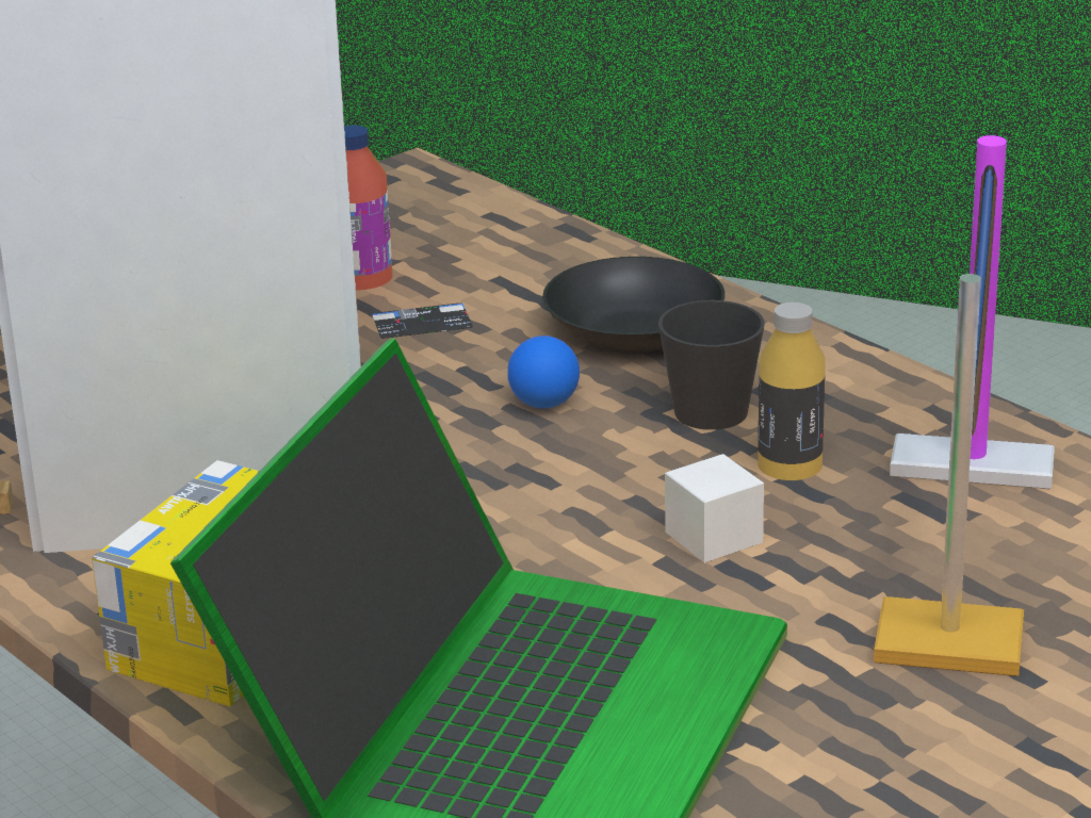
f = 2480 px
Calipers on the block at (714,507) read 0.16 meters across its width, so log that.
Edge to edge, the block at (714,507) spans 0.16 meters.
